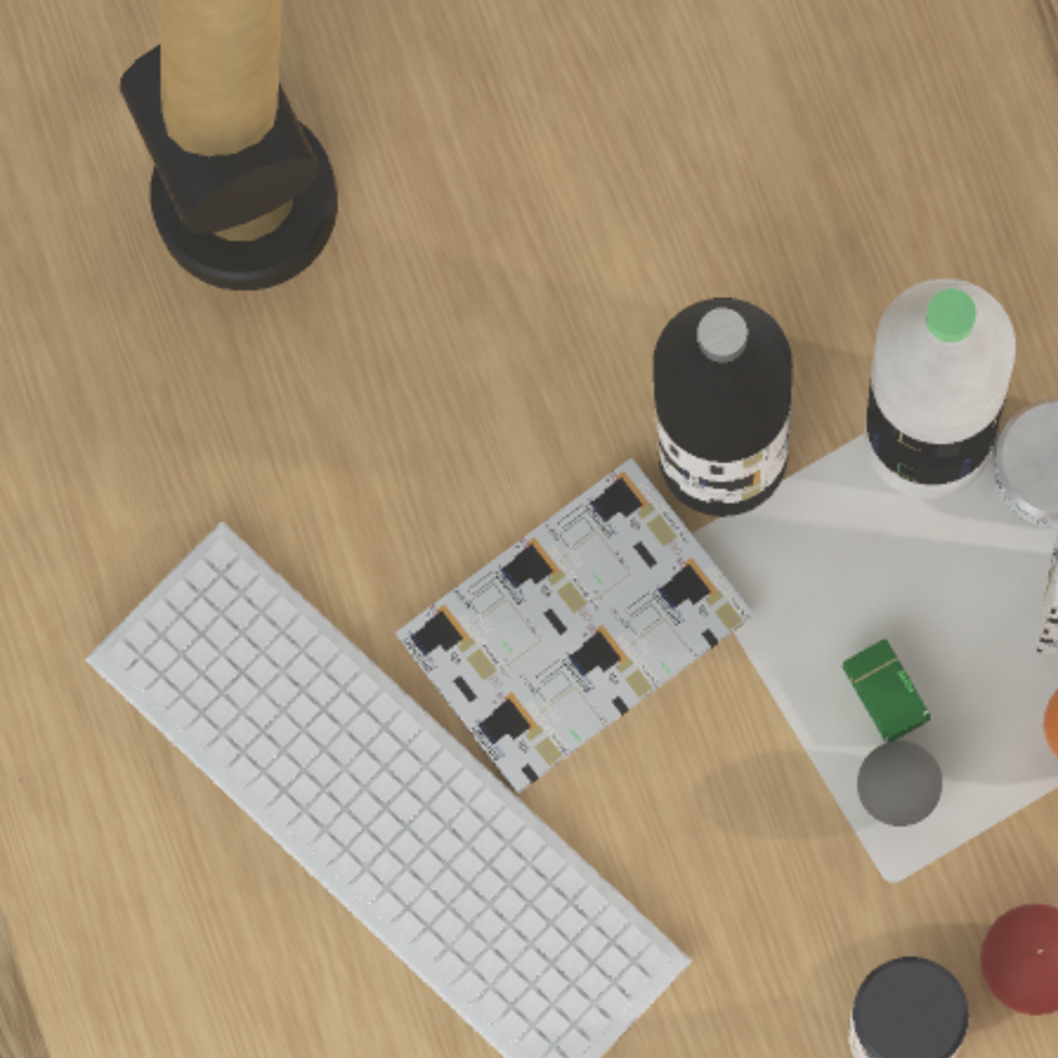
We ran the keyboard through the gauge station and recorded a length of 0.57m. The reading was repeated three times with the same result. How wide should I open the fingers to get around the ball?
0.07m.
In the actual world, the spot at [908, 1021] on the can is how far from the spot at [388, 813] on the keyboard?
0.5m.
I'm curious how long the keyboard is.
0.57m.
